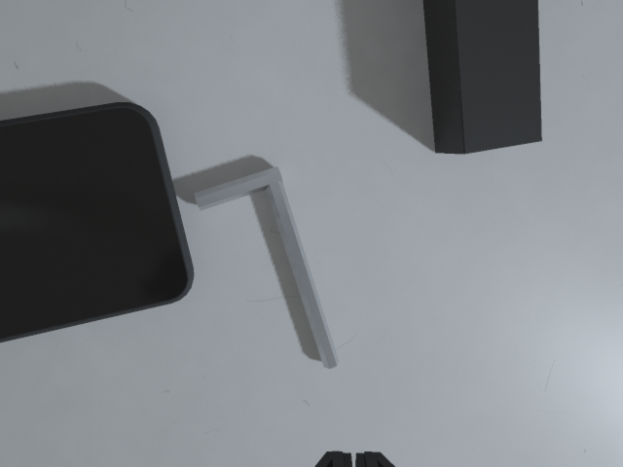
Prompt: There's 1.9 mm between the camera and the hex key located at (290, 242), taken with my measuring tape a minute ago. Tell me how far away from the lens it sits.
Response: I think there's been a mix-up: it looks like 164 mm, not 1.9 mm.

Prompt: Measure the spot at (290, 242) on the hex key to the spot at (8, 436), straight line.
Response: 125 mm

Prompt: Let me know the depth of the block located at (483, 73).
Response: 149 mm

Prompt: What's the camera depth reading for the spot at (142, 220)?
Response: 150 mm

